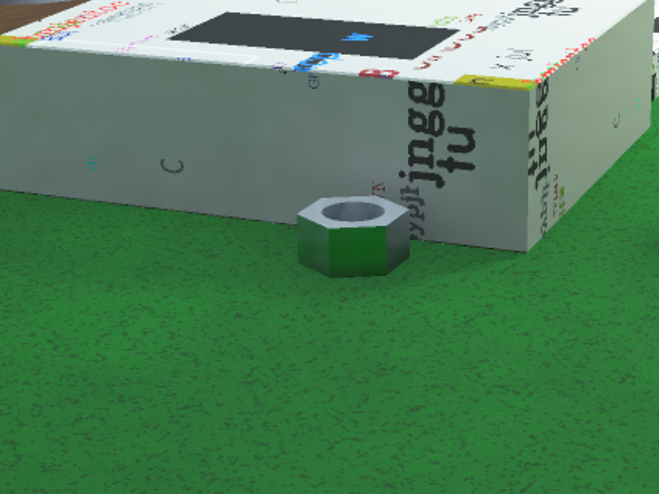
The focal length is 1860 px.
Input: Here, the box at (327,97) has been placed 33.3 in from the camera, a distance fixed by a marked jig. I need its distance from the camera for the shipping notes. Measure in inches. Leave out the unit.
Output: 33.3
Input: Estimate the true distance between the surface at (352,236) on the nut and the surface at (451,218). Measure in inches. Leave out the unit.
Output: 2.4
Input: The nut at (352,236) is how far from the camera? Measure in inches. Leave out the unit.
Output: 31.5
